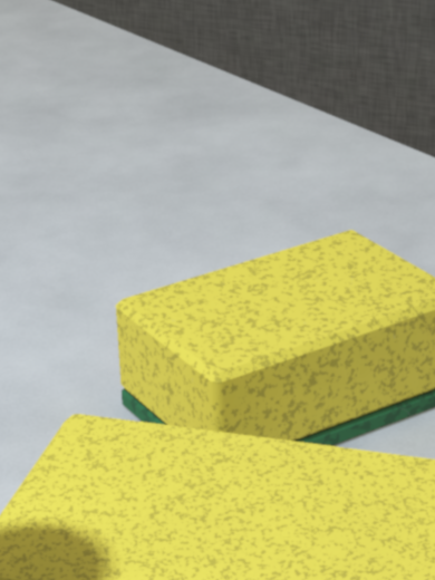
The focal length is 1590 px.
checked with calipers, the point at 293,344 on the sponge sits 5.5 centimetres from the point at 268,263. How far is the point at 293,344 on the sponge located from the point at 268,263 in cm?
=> 5.5 centimetres
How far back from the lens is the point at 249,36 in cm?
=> 302.6 centimetres
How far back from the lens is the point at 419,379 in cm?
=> 50.2 centimetres
